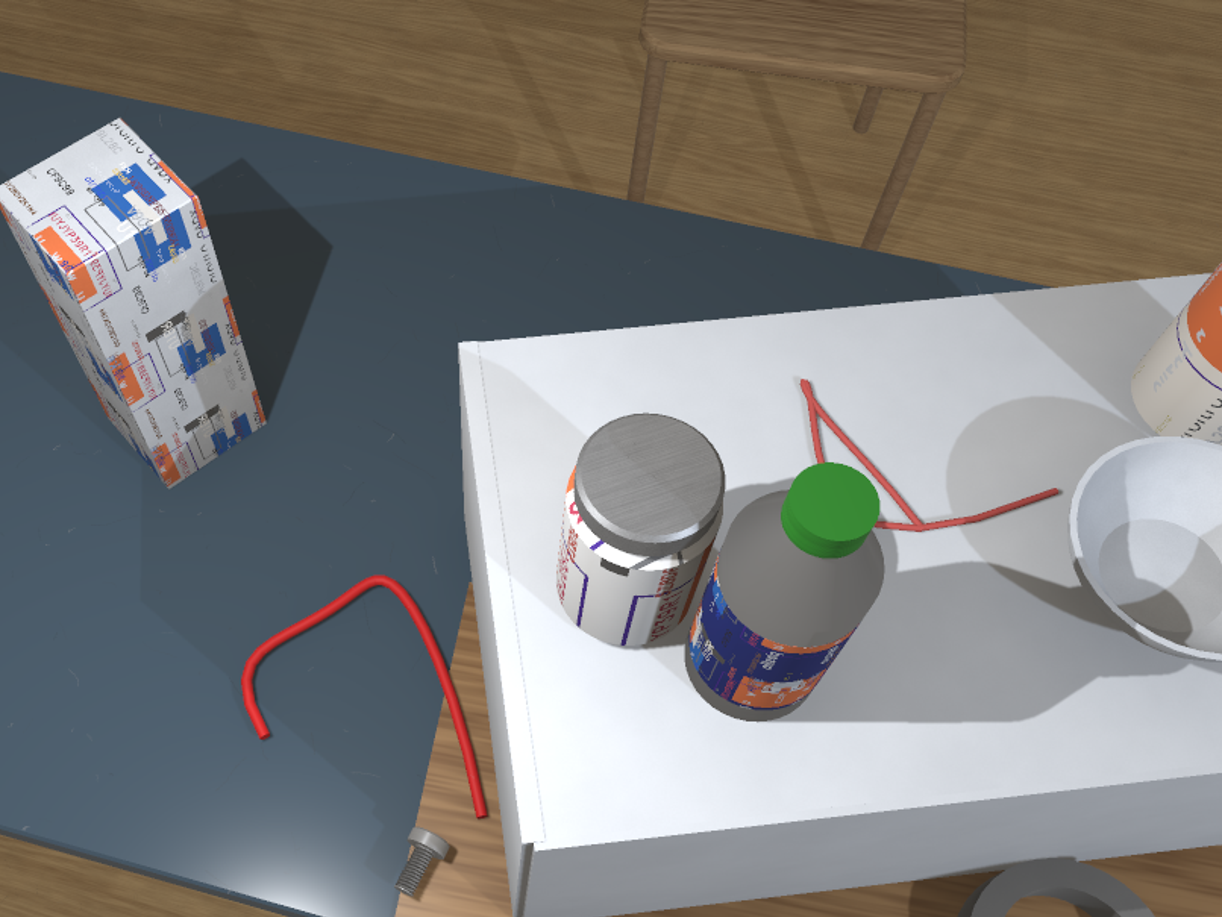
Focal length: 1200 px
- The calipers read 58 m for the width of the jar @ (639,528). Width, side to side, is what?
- That 58 m doesn't fit this picture. I'd estimate 58 mm.
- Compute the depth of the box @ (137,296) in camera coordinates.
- 627 mm
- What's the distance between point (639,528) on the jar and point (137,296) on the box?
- 330 mm
